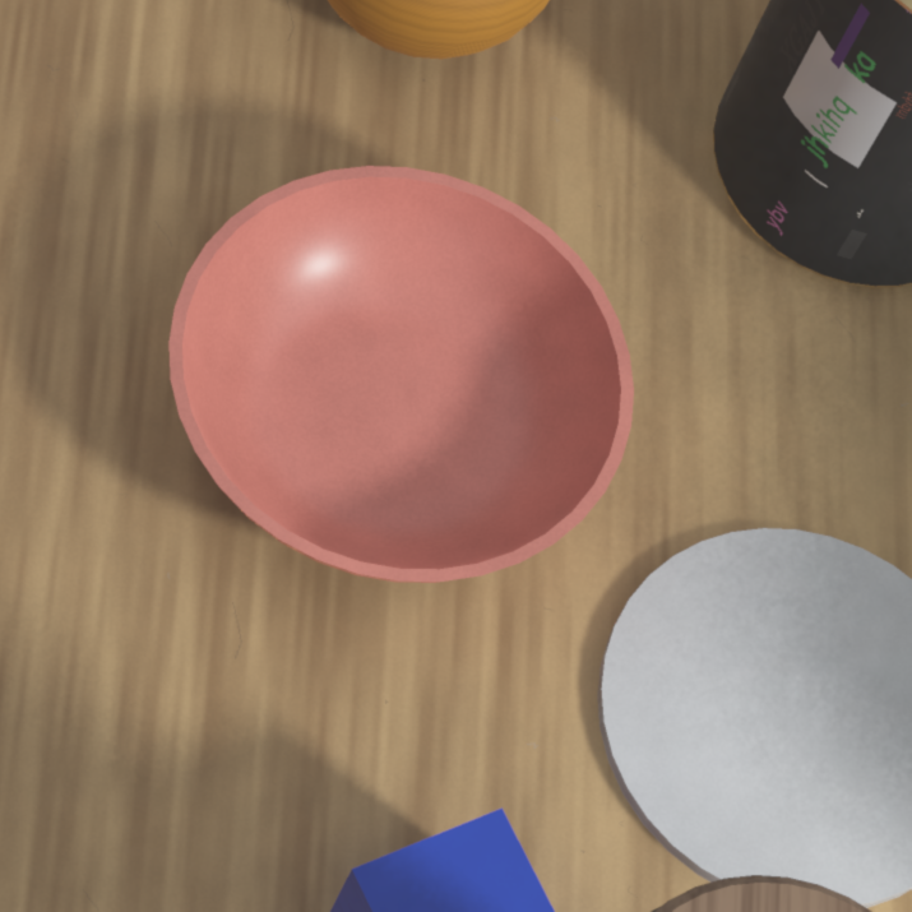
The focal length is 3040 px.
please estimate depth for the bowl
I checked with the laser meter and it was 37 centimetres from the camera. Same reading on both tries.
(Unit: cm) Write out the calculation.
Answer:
Distance from the camera = 37.0 cm (given)
There's nothing to calculate: the depth is 37.0 cm.
